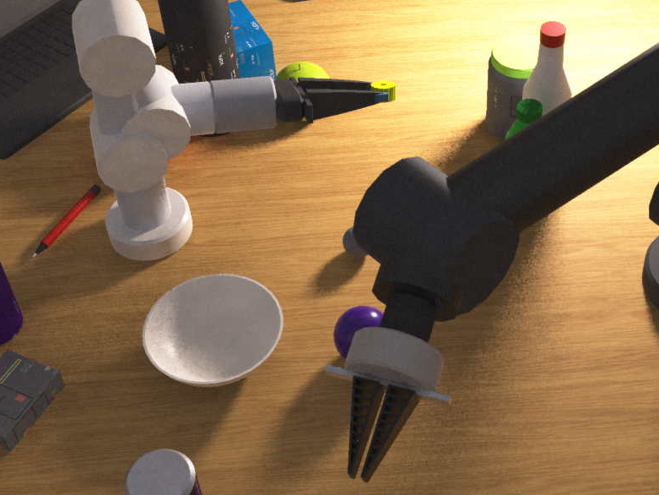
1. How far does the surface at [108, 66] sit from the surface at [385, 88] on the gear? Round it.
About 0.34 m.
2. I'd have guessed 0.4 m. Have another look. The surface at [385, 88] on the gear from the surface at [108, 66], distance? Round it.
About 0.34 m.
